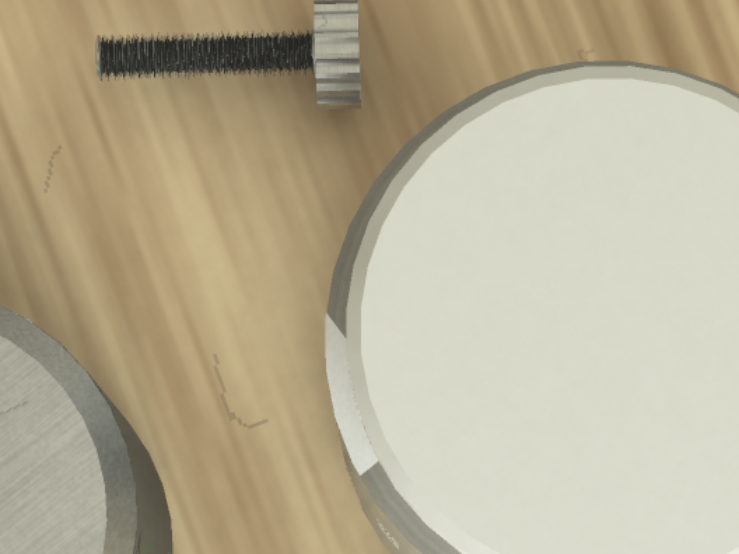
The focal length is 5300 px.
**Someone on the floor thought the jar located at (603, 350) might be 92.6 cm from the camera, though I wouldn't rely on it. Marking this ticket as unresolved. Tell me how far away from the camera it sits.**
72.1 cm

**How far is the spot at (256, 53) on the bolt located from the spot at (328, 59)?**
1.3 cm

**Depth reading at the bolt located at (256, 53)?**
86.6 cm

